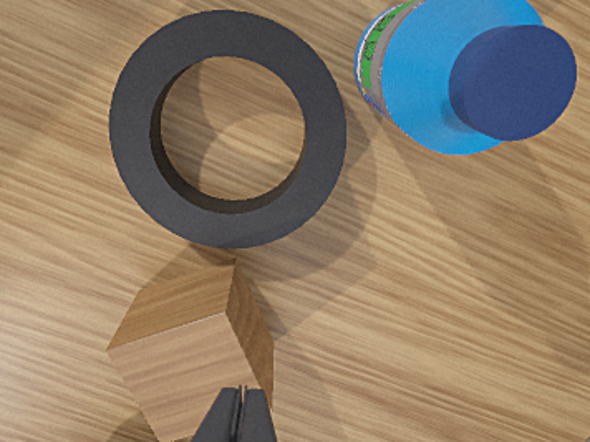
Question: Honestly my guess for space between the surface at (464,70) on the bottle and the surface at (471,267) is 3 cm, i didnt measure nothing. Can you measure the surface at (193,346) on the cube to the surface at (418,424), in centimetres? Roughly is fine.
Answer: ~18 cm

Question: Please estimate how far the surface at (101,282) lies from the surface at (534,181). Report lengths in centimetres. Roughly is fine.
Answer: ~25 cm

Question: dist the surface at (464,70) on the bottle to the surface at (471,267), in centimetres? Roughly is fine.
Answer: ~18 cm

